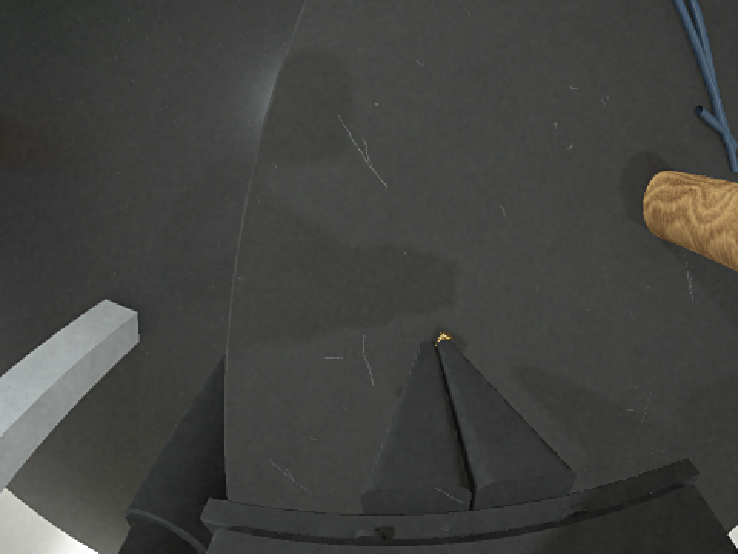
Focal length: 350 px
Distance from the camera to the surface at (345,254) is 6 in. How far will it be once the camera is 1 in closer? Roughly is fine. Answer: 5 in
